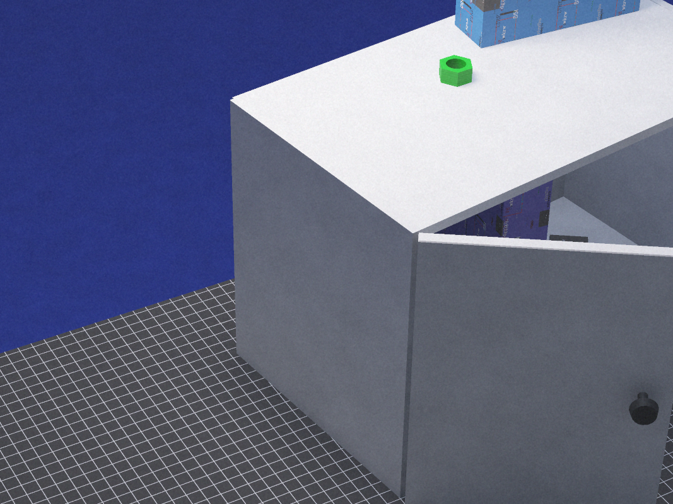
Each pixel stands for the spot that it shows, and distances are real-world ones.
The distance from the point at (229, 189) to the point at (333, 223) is 2.19 m.
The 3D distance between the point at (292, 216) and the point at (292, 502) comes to 0.29 m.
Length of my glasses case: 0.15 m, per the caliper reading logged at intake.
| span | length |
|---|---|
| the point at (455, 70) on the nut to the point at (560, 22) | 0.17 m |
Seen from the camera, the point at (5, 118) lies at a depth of 4.1 m.
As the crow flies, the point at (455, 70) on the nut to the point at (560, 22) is 0.17 m.
